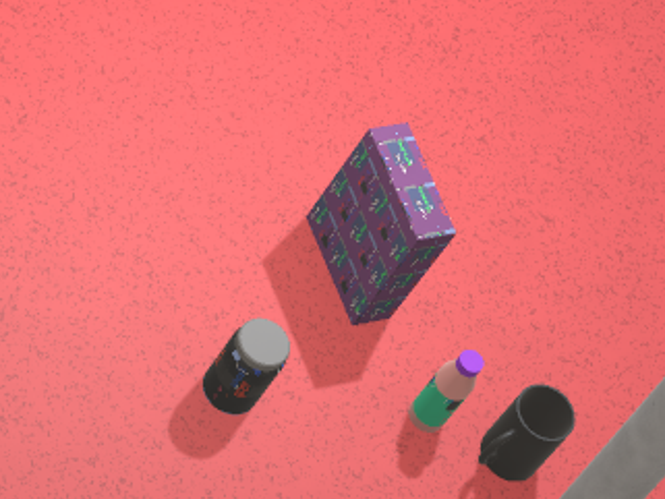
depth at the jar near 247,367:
4.3m
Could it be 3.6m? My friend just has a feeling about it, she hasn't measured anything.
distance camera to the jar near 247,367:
4.3m
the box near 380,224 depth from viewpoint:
4.4m
